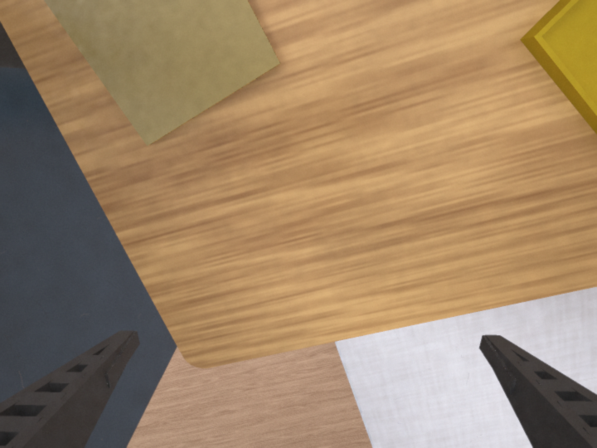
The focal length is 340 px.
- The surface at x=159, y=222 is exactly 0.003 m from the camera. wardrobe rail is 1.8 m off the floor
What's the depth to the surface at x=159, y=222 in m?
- About 0.194 m, going by the photo. Is 0.003 m a typo?
